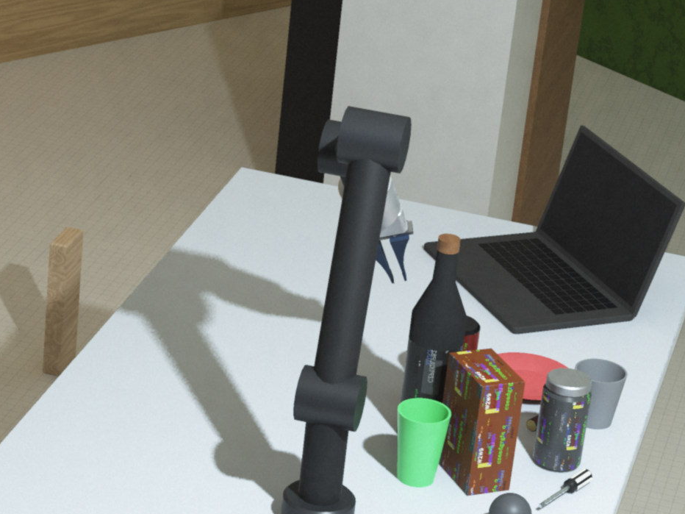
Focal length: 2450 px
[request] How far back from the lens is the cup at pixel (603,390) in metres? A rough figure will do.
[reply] ~3.4 metres
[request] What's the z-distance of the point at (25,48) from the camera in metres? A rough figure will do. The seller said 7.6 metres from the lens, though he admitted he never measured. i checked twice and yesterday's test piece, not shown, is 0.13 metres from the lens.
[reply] ~7.1 metres
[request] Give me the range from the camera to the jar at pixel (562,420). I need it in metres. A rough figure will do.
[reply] ~3.3 metres
